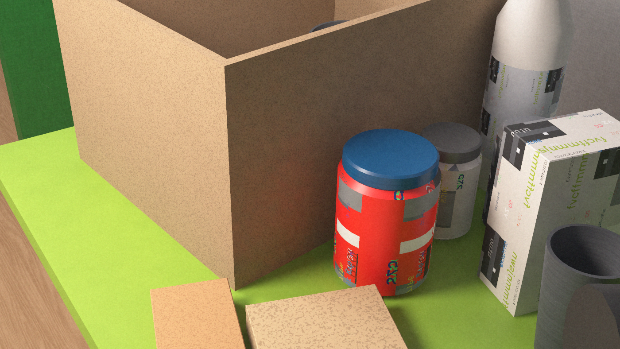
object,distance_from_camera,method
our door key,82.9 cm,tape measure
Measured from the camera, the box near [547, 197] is 57 cm away.
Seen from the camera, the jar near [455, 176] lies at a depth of 67.9 cm.
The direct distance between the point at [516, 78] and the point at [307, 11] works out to 35.1 cm.
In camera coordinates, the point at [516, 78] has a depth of 72.2 cm.
